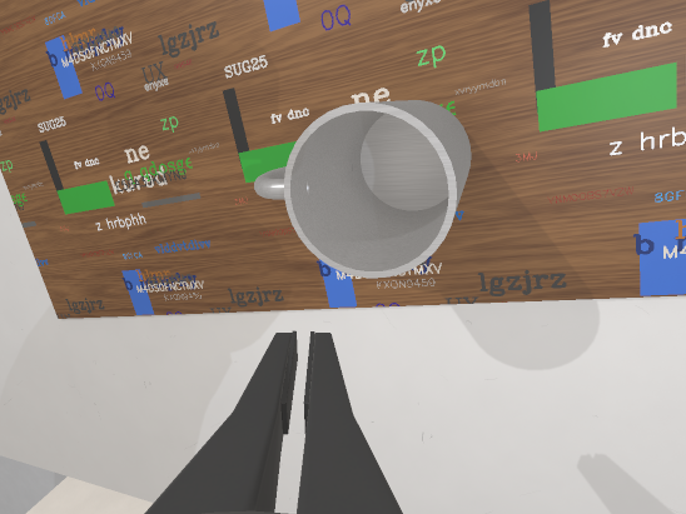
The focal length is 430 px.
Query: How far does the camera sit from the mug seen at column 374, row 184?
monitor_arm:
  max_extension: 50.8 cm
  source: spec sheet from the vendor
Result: 28.6 cm.
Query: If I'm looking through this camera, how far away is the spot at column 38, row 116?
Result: 36.3 cm.
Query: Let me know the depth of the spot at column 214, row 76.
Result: 30 cm.
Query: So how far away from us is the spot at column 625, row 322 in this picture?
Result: 27.4 cm.
